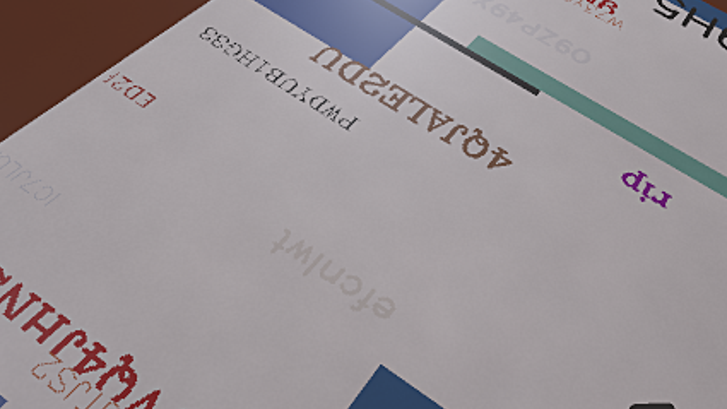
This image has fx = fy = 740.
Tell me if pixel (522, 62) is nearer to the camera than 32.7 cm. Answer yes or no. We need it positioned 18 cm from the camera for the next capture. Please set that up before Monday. yes
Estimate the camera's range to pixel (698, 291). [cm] 18.9 cm
